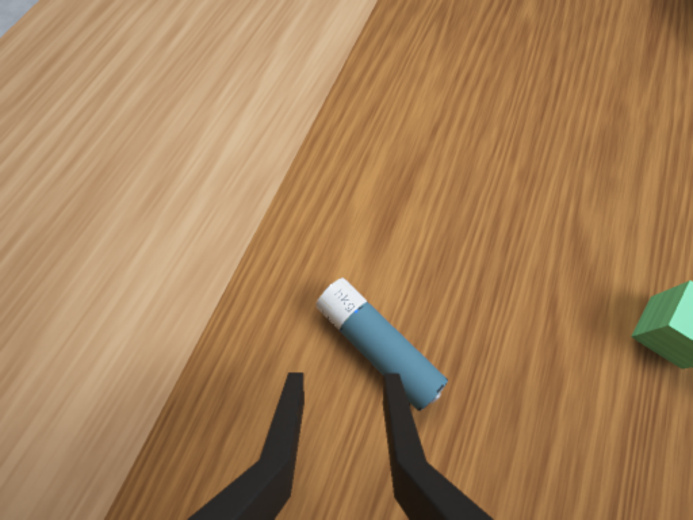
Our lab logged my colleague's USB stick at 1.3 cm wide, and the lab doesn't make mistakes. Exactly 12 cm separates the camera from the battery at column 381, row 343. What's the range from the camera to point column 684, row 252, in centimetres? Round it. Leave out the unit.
14
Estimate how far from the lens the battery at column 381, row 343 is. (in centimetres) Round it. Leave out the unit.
12
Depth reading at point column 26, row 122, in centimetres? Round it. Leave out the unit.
16
